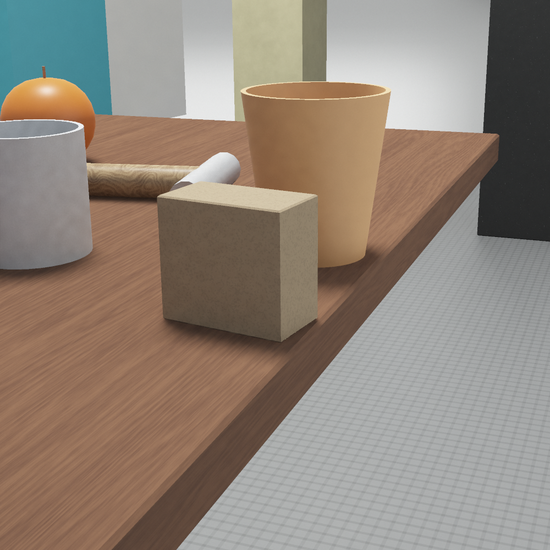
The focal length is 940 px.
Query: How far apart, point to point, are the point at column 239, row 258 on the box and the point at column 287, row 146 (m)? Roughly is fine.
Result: 0.11 m
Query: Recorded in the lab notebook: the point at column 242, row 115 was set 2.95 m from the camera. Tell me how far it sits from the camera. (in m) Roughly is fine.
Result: 2.95 m
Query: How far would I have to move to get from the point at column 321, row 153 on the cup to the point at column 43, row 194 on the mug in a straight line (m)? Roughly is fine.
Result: 0.16 m
